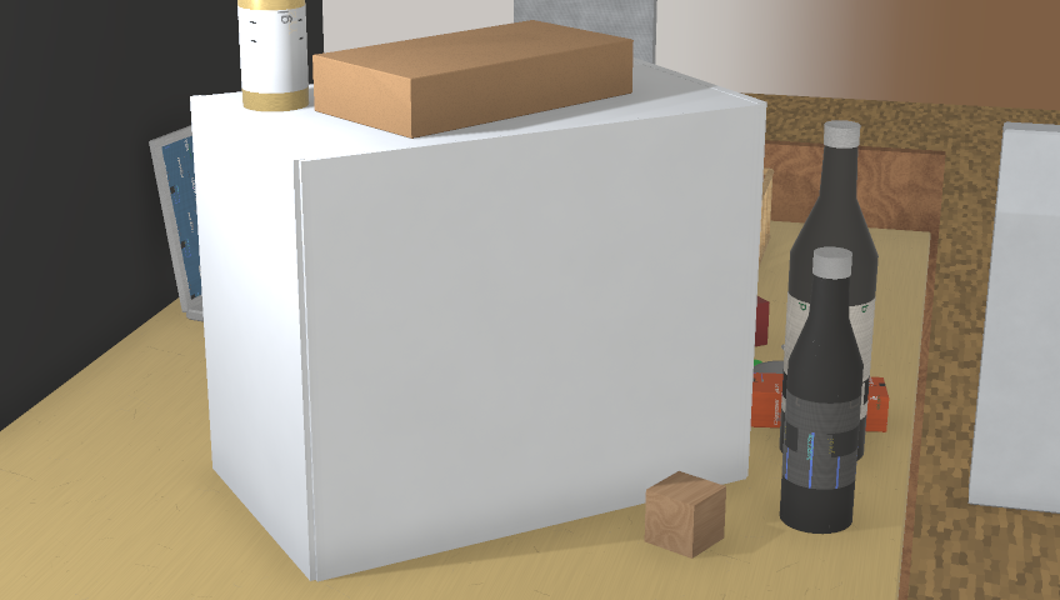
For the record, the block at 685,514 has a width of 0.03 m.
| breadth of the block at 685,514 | 0.03 m |
